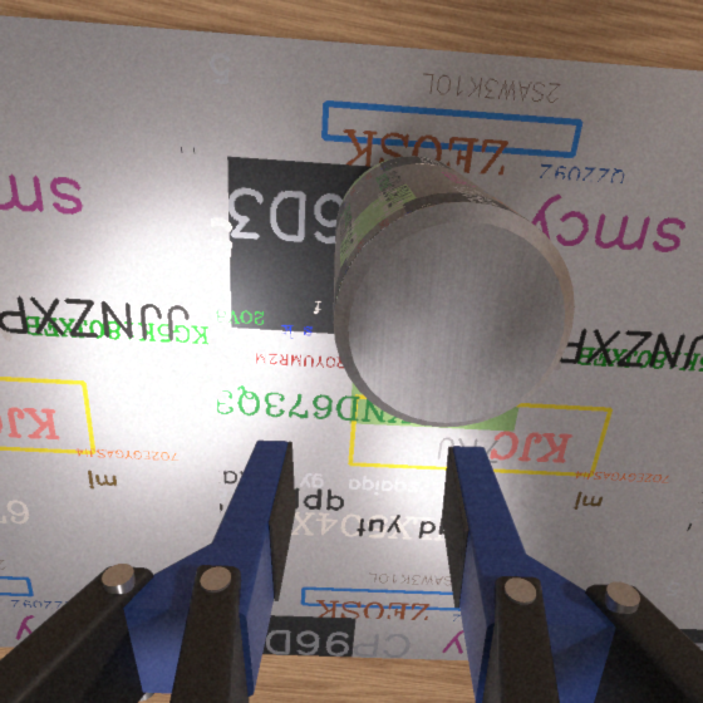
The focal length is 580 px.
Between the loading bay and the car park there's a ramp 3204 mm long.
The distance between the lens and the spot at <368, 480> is 323 mm.
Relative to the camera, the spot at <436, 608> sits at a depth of 365 mm.
